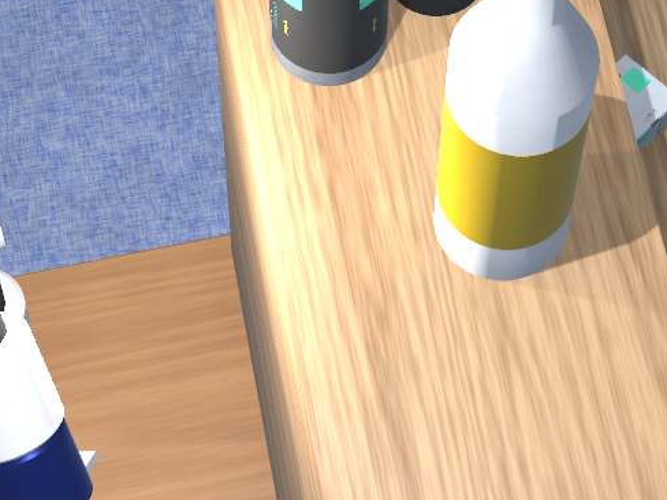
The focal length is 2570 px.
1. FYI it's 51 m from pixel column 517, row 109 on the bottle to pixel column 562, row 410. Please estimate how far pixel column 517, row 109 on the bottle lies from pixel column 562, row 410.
51 m can't be right. It looks like about 0.2 m.
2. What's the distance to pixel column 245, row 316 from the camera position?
About 2 m from the camera.
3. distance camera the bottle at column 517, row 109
That's 1.3 m.
